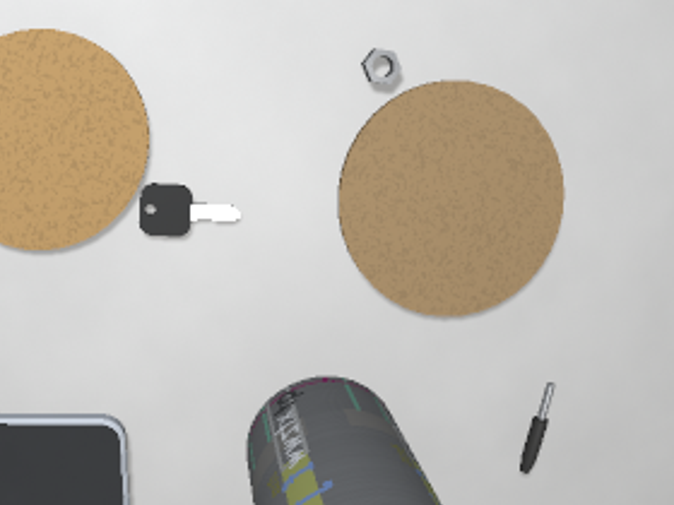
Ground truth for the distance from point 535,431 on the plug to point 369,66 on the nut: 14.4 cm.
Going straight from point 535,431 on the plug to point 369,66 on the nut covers 14.4 cm.
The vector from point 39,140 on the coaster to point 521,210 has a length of 15.7 cm.
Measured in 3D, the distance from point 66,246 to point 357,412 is 10.4 cm.
